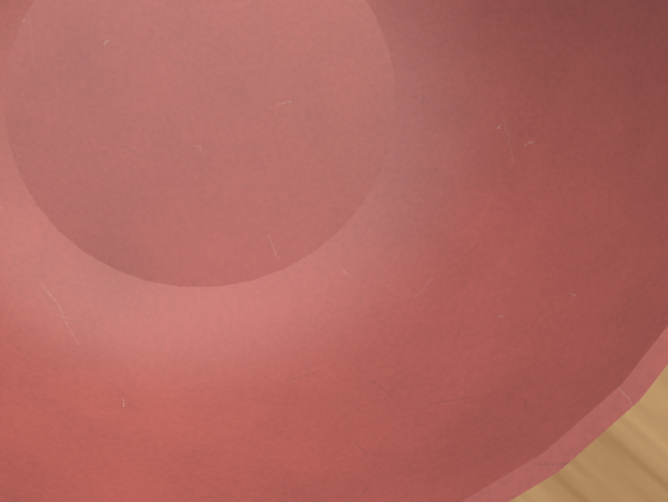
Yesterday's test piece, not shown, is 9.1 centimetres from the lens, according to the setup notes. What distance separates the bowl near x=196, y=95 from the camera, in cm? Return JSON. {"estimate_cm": 26.8}
